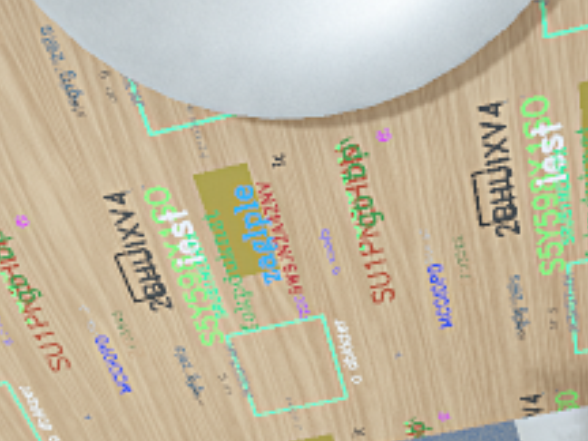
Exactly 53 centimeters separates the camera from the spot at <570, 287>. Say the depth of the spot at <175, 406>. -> About 57.6 centimeters.
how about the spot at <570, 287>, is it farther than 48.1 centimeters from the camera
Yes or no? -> Yes.
